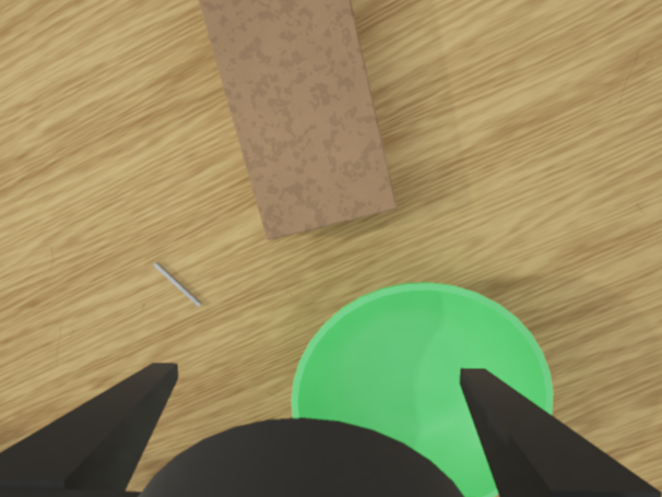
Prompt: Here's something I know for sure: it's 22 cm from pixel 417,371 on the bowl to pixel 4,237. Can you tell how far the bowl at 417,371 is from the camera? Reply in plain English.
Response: 23.8 cm from the camera.

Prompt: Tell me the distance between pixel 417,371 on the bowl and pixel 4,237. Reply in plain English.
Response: 22 cm

